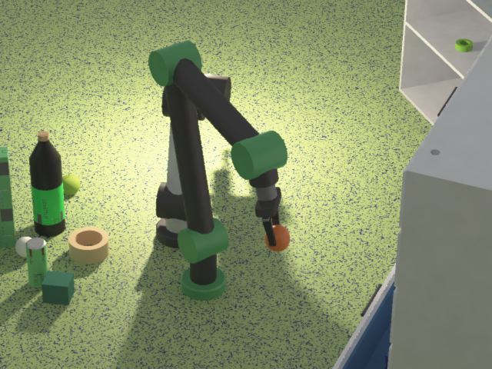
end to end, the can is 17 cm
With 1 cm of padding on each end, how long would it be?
19 cm
